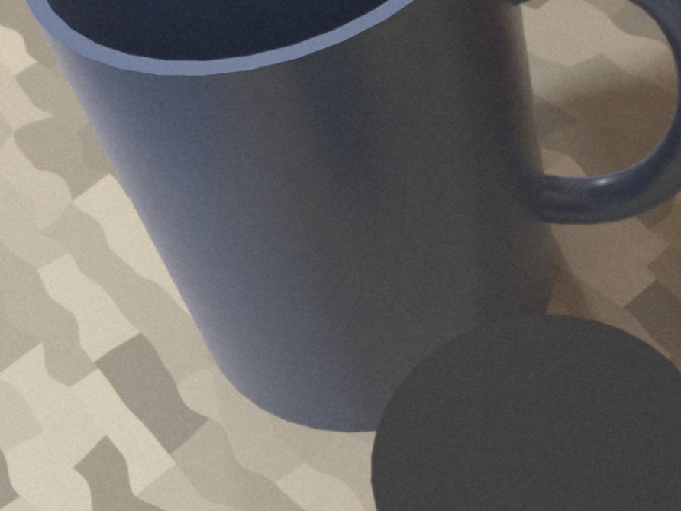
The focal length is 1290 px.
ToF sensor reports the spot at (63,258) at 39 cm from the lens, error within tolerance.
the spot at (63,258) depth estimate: 39 cm
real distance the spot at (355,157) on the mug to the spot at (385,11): 3 cm
